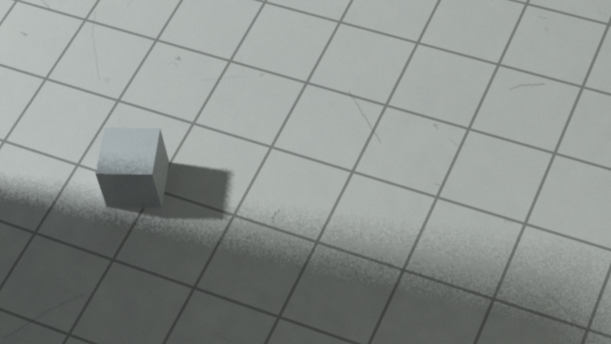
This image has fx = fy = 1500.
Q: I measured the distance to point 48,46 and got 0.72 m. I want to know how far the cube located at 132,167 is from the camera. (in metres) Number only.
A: 0.641
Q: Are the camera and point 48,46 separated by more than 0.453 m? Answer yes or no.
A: yes
